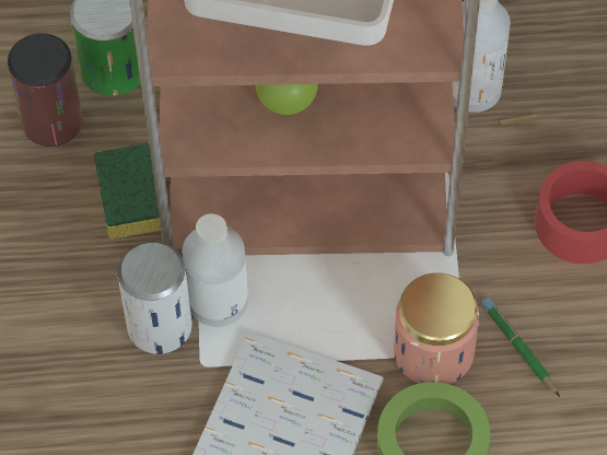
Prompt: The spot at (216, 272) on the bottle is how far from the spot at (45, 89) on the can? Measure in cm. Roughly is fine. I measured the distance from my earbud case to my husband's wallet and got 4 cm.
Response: 28 cm

